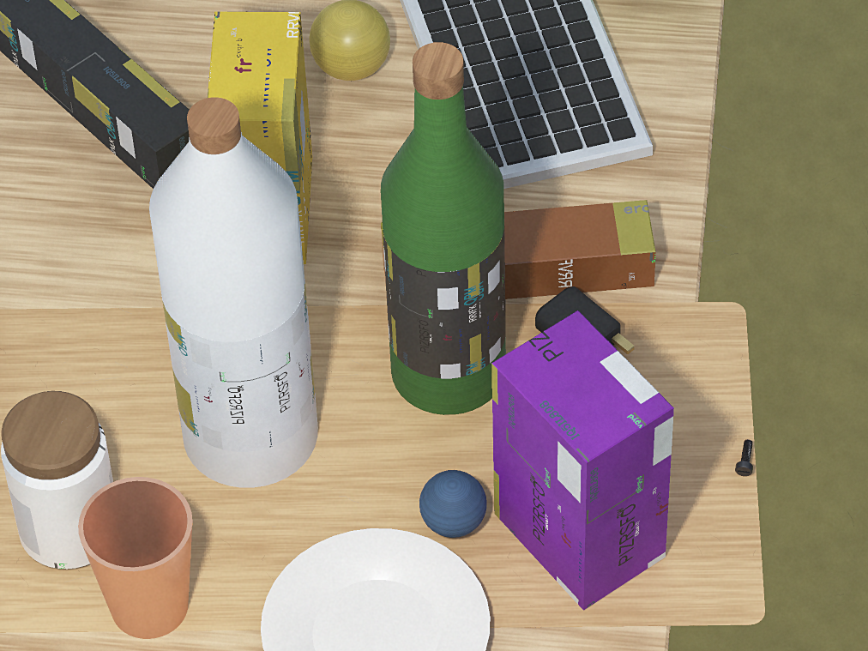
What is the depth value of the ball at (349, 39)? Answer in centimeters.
Approximately 229 centimetres.
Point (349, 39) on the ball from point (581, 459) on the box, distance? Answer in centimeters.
Approximately 47 centimetres.
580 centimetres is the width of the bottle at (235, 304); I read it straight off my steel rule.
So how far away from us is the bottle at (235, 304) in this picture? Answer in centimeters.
Approximately 197 centimetres.
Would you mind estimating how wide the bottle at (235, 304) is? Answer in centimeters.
About 9 centimetres, going by the photo. Is 580 centimetres a typo?
